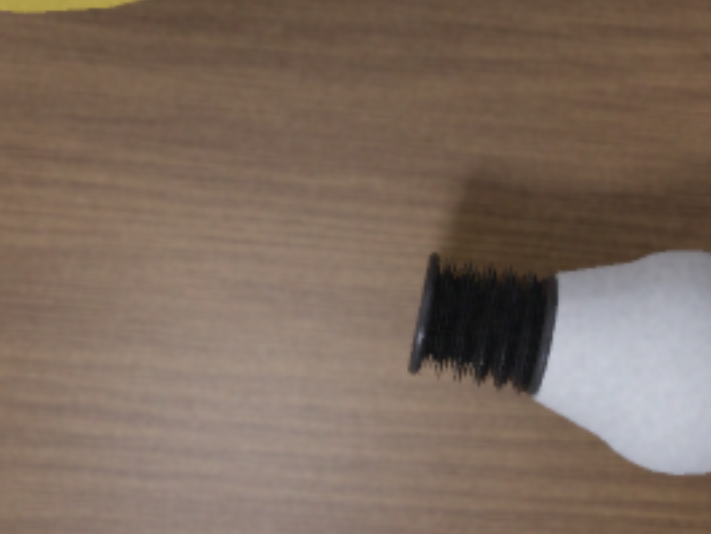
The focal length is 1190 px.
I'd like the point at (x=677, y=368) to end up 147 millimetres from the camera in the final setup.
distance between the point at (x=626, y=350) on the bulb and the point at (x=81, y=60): 126 millimetres
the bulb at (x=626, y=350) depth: 219 millimetres
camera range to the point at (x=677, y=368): 214 millimetres
